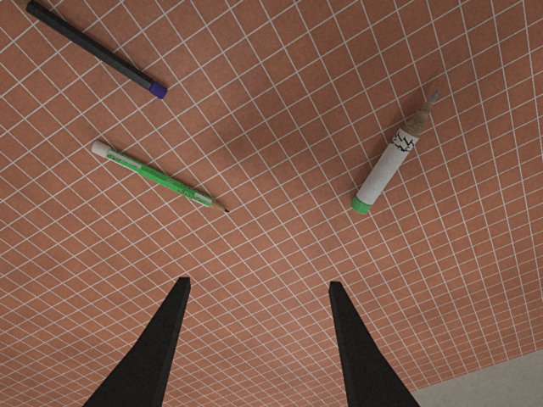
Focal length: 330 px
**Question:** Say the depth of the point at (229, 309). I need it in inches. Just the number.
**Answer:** 12

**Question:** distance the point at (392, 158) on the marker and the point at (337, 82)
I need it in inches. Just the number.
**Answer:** 2.4

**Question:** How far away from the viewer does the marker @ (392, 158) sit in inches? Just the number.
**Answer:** 8.4

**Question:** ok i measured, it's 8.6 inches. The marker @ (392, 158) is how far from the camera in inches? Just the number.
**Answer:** 8.6

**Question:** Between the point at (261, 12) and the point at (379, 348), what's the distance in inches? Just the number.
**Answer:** 13.4

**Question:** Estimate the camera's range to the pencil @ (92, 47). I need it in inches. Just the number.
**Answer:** 7

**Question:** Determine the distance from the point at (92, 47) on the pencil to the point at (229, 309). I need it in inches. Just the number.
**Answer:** 9.2

